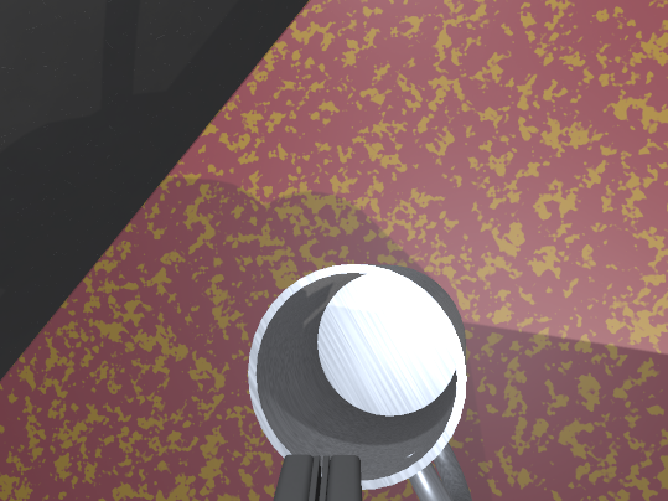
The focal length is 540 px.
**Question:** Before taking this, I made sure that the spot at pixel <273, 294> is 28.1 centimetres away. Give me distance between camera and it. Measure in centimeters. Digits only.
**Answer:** 28.1

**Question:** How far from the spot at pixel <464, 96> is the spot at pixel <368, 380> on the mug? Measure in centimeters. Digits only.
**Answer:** 14.7

